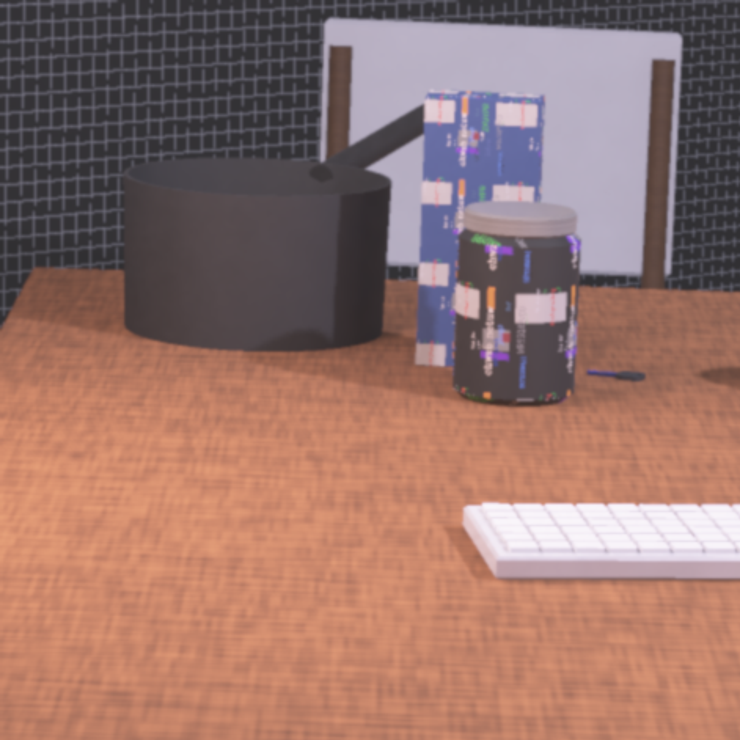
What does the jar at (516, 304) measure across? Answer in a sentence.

The jar at (516, 304) has a width of 0.08 meters.

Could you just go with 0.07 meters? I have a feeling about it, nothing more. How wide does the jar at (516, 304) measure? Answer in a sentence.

The true width of the jar at (516, 304) is 0.08 meters.

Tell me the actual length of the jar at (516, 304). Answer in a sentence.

The longest visible dimension of the jar at (516, 304) is 0.14 meters.

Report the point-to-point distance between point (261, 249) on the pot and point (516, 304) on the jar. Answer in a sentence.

The straight-line distance between point (261, 249) on the pot and point (516, 304) on the jar is 0.25 meters.

